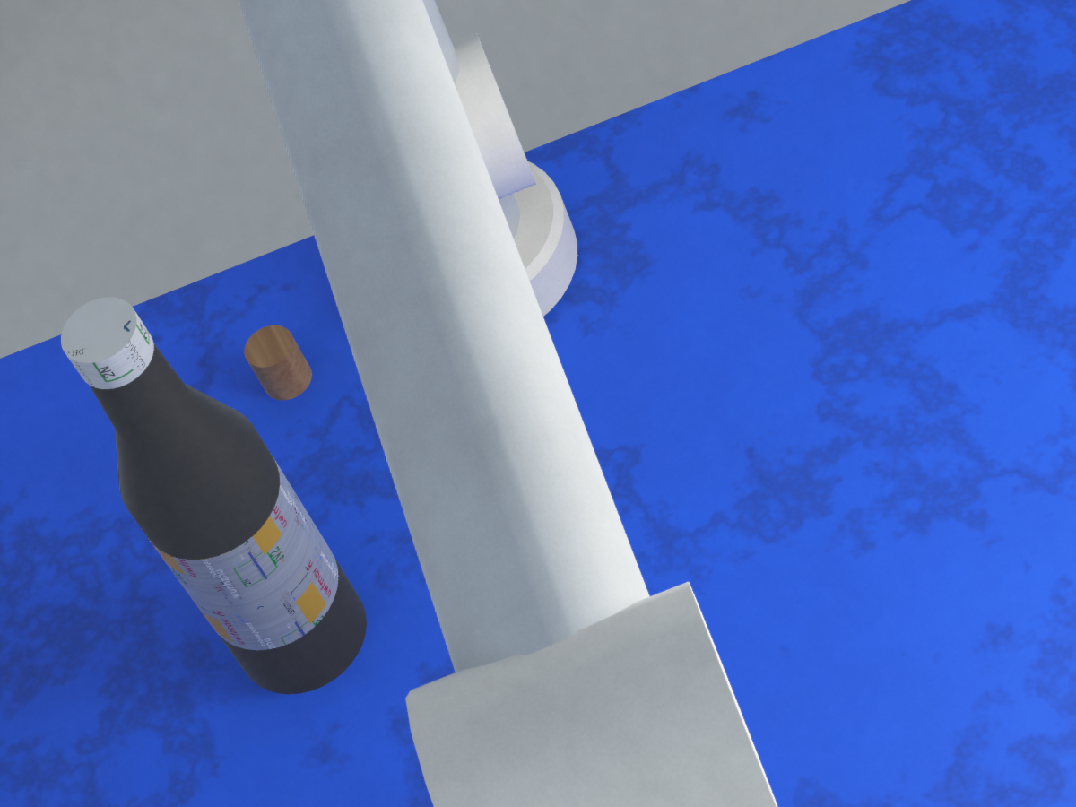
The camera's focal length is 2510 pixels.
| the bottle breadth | 0.058 m. |
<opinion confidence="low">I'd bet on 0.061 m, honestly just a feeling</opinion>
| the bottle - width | 0.058 m. |
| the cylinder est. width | 0.024 m. |
